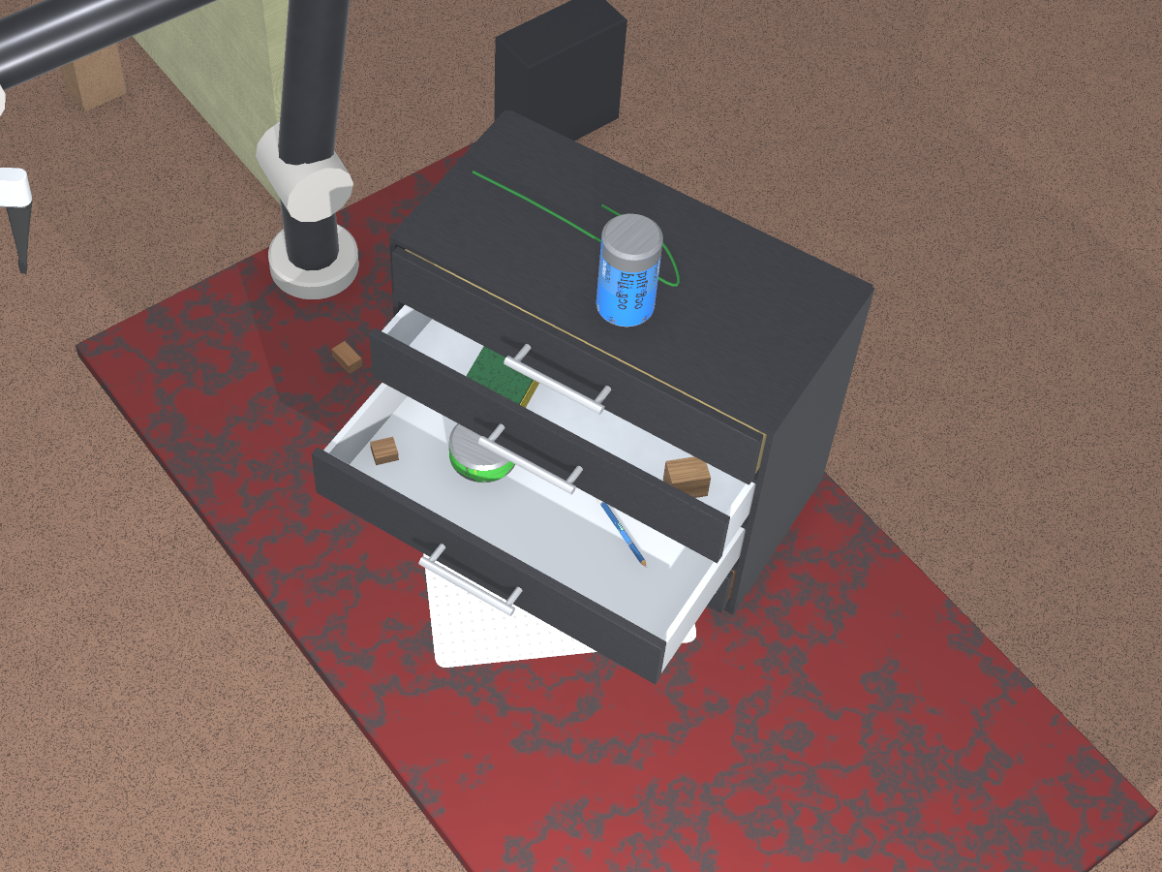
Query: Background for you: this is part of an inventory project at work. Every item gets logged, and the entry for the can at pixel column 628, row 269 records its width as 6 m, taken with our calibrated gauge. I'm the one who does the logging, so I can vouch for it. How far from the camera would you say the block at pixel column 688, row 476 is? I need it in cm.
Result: 215 centimetres.
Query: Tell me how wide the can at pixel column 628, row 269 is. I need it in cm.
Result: That 6 m doesn't fit this picture. I'd estimate 6 centimetres.
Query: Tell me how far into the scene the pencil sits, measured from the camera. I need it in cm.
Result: 226 centimetres.
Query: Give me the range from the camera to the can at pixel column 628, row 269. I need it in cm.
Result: 200 centimetres.
